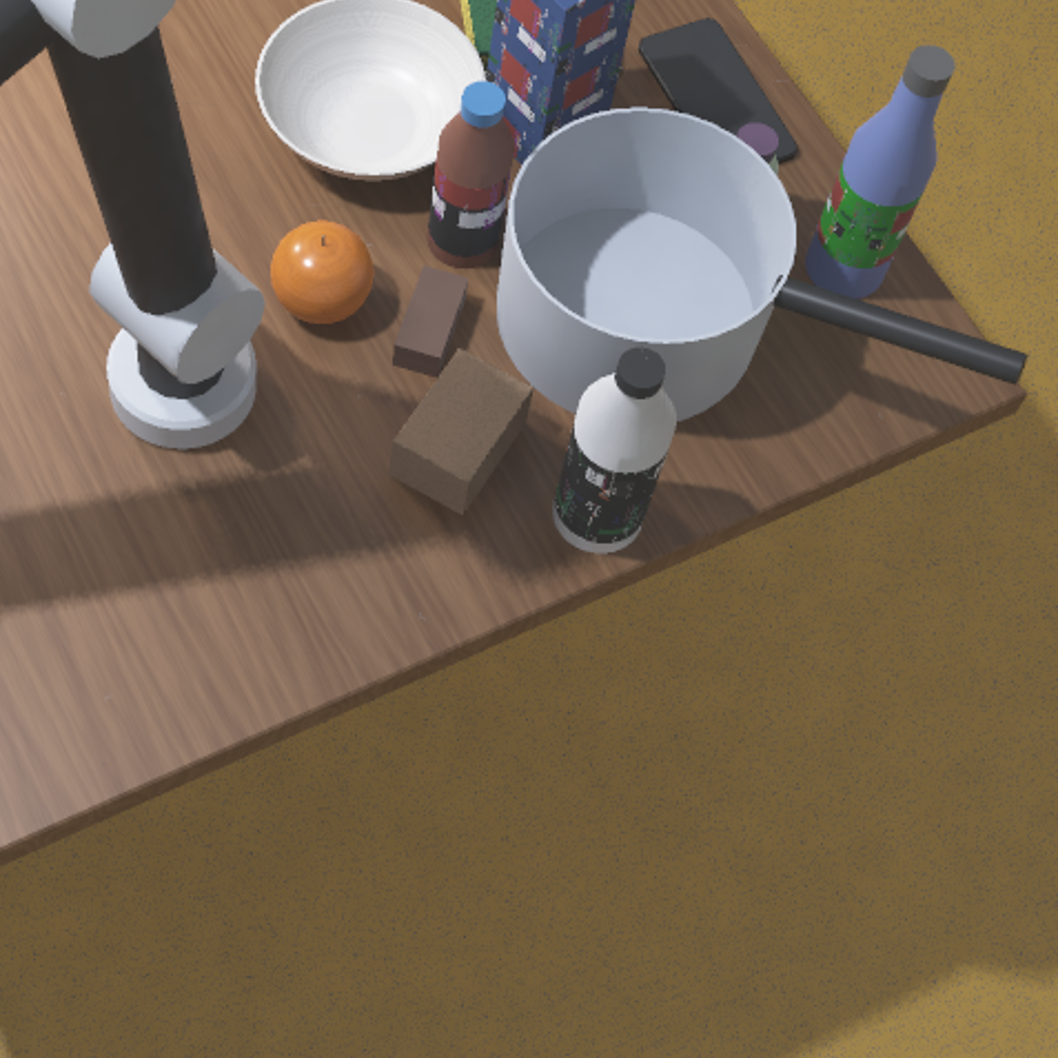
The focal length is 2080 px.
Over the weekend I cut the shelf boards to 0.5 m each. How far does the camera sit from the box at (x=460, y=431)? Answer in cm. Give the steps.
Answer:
Real size ~ 6.6 cm
Opposite edges: (420, 404), (499, 457)
Size in pixels = sqrt((499 - 420)**2 + (457 - 404)**2) = 95 px
Depth = focal length * real size / size in pixels = 2080 * 6.6 / 95 = 144.5 cm
